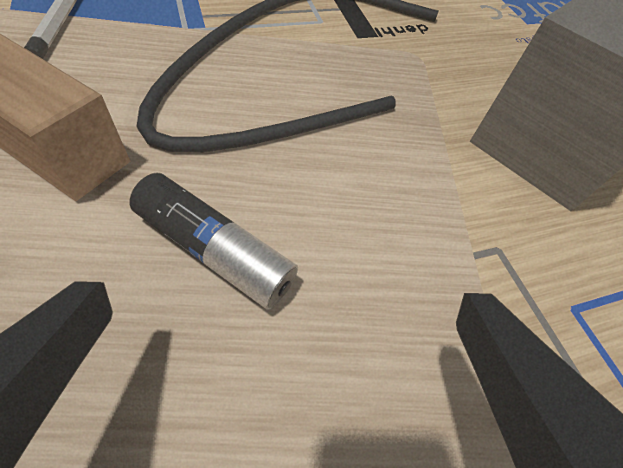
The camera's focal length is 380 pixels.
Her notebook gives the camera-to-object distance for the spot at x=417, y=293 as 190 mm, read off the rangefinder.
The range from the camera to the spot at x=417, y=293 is 190 mm.
